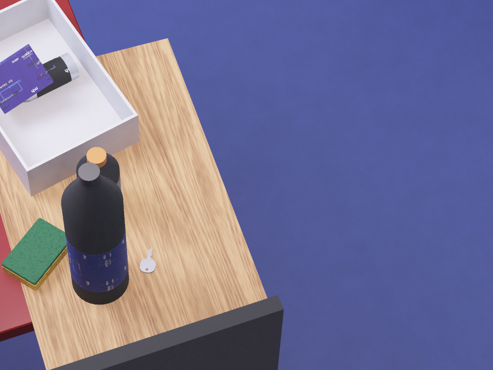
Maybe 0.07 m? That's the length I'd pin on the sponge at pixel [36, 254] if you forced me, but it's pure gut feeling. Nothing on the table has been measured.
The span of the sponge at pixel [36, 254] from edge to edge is 0.07 m.
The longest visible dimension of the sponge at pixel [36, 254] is 0.1 m.
